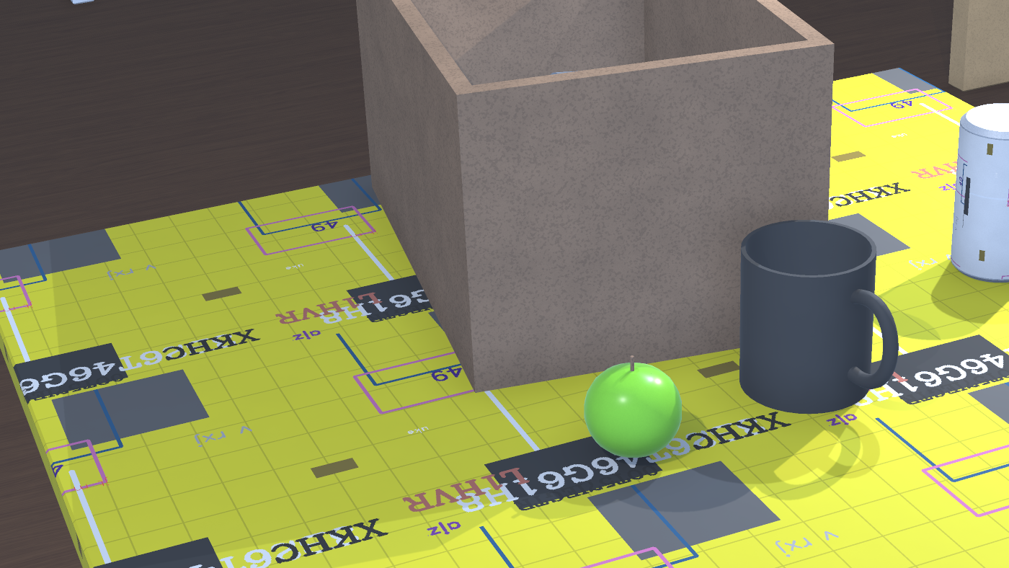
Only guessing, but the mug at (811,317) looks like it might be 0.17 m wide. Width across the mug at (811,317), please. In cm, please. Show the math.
Depth ≈ 121.2 cm
Endpoints: (740, 316), (892, 316)
Size in pixels = 892 - 740 = 152 px
Focal length ≈ 1850 px
Real size = depth · size in pixels / focal length = 121.2 · 152 / 1850 = 10.0 cm
